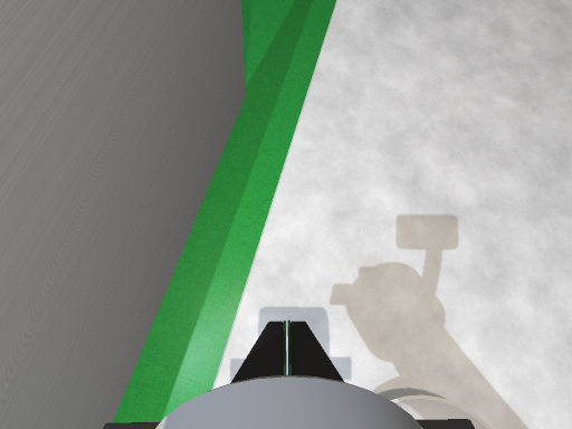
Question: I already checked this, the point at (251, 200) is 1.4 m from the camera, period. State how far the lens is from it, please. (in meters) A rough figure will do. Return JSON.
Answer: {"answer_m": 1.4}

